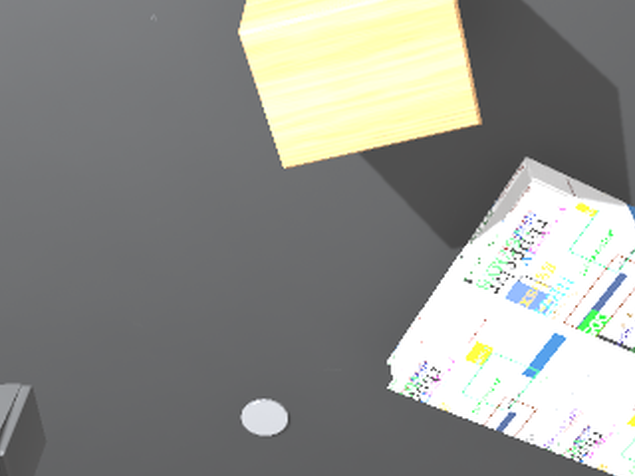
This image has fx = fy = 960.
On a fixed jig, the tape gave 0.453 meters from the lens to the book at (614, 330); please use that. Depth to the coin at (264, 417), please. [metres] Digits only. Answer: 0.513
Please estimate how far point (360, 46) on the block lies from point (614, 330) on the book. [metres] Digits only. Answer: 0.213
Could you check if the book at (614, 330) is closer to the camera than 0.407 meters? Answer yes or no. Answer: No
